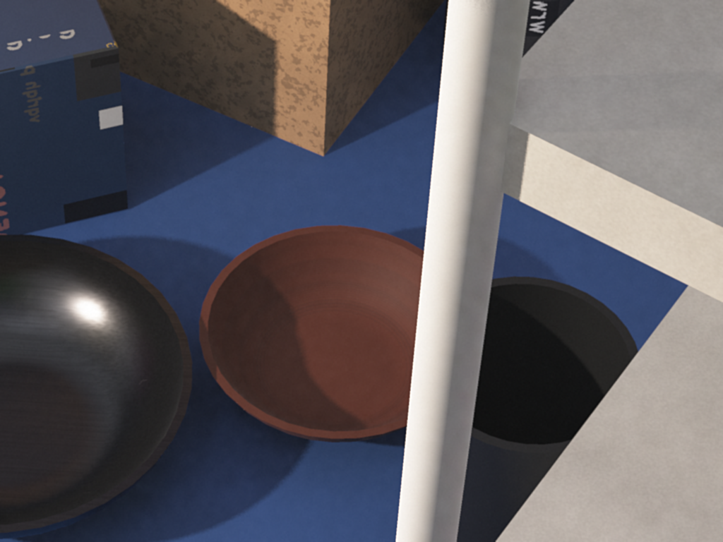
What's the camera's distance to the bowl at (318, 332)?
Roughly 30.2 inches.

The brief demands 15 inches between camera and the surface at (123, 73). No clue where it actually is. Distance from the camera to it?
Roughly 33.6 inches.

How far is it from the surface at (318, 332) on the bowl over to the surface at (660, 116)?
Roughly 16.8 inches.

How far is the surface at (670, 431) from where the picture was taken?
Roughly 20.4 inches.

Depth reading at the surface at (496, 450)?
Roughly 24.4 inches.

